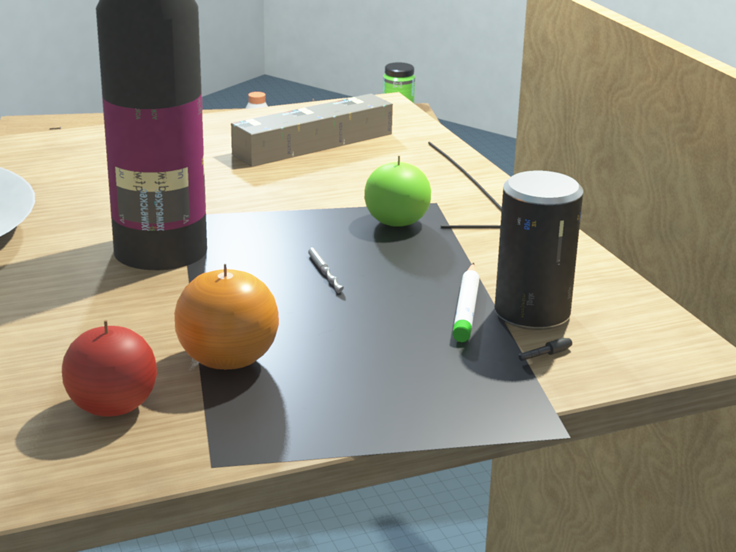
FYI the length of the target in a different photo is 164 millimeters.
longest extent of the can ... 134 millimeters.
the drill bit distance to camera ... 1186 millimeters.
